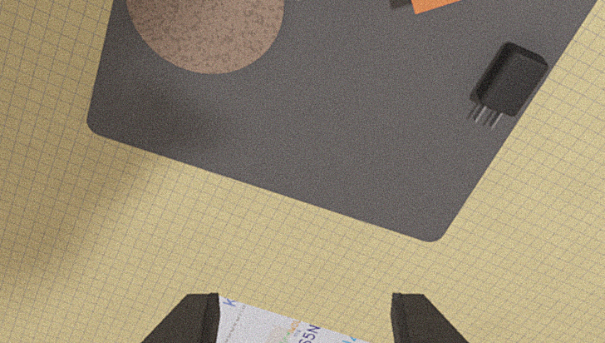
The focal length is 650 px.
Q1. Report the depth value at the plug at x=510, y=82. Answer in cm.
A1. 41.2

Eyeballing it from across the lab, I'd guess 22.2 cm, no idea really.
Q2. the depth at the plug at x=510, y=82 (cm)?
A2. 41.2

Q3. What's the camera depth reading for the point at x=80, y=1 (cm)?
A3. 41.6

